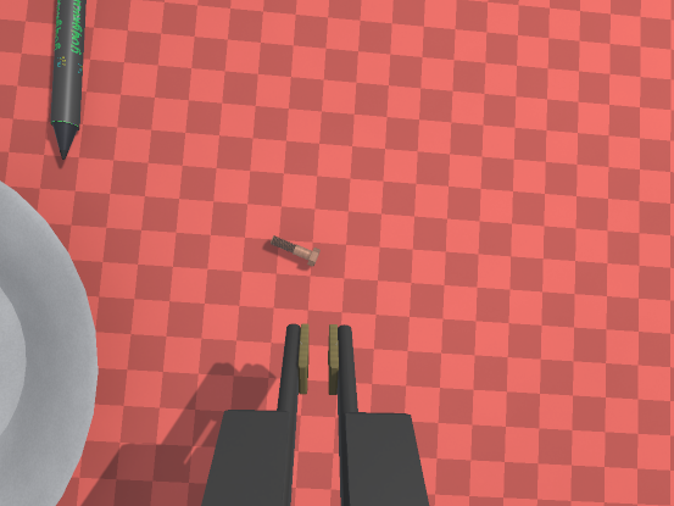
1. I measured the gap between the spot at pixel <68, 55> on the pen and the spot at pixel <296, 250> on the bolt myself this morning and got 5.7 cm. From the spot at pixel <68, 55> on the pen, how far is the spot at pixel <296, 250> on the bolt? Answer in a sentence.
No need to estimate: it's 5.7 cm.
